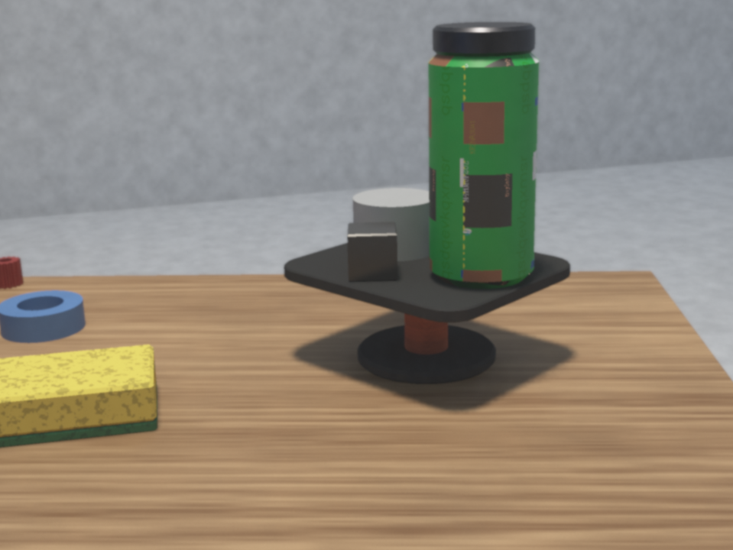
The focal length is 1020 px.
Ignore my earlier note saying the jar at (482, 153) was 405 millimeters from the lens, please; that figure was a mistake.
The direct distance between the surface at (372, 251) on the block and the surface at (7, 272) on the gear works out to 363 millimeters.
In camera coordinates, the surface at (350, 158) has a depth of 4033 millimeters.
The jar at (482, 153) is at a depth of 552 millimeters.
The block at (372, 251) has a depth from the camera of 593 millimeters.
